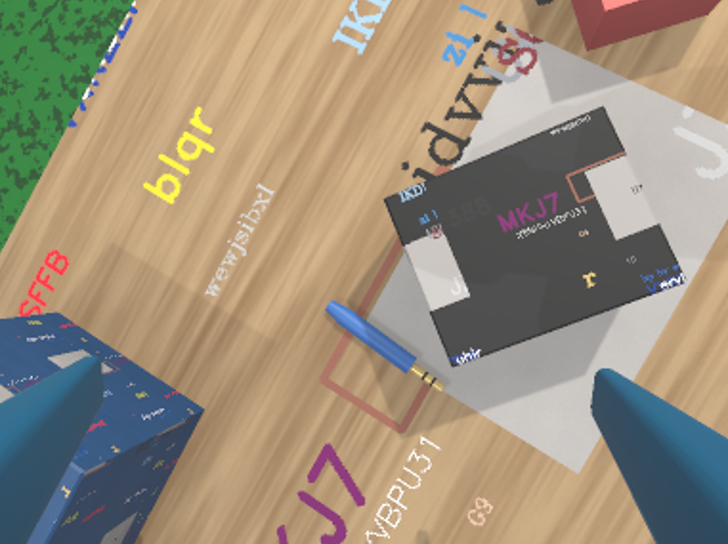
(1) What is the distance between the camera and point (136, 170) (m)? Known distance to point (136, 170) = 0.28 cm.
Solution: About 0.28 metres, going by the photo. Is 0.28 cm a typo?
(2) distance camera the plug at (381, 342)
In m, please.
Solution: 0.25 metres.
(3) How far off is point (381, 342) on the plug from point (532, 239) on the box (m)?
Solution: 0.08 metres.
